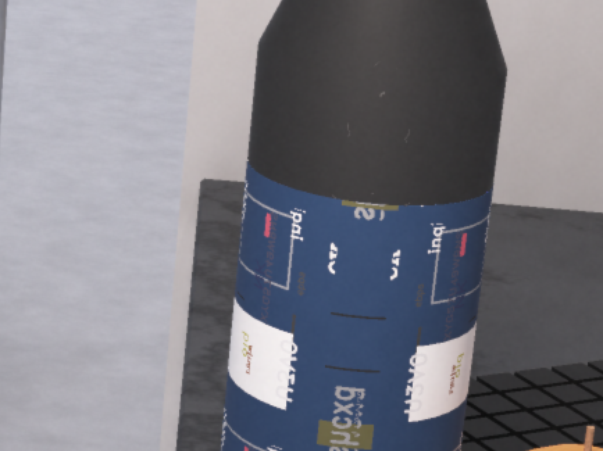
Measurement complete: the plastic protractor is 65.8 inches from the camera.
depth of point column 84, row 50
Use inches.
169.7 inches from the camera.
